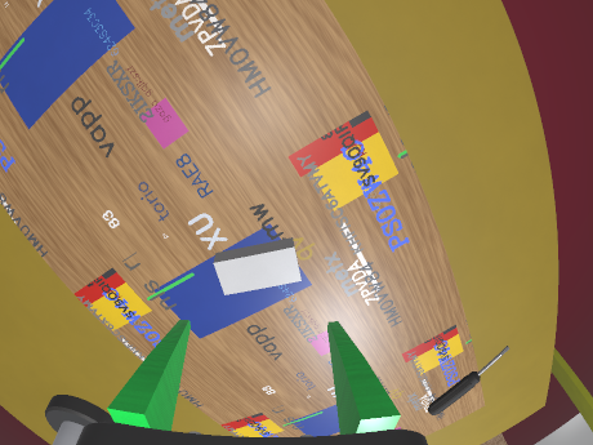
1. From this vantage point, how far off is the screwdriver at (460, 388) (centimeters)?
Around 28.3 cm.
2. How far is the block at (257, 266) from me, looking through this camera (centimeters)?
Around 19.9 cm.
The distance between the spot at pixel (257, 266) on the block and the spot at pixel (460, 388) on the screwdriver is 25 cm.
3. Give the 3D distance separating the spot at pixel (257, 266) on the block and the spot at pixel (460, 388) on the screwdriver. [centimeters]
25 cm.
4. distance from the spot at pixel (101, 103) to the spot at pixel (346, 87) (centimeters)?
Around 13.8 cm.
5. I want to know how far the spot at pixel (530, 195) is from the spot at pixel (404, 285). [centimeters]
Around 12 cm.
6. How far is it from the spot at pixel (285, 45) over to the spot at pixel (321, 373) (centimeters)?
Around 24.2 cm.
